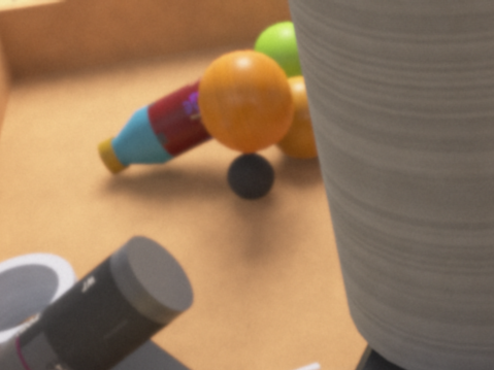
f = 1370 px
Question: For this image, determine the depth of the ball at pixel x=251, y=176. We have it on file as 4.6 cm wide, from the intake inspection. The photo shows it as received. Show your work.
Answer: Real size = 4.6 cm (from the question)
Edges: (227, 176), (274, 176)
Apparent size = 274 − 227 = 47 px
Depth = focal length × real size ÷ apparent size = 1370 × 4.6 ÷ 47 = 134.1 cm
